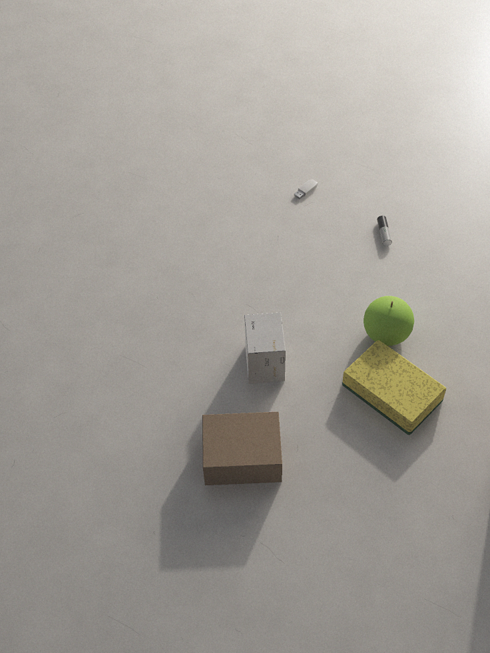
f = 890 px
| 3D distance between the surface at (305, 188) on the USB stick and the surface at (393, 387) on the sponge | 396 mm. |
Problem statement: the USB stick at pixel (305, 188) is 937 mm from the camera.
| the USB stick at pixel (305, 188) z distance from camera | 937 mm. |
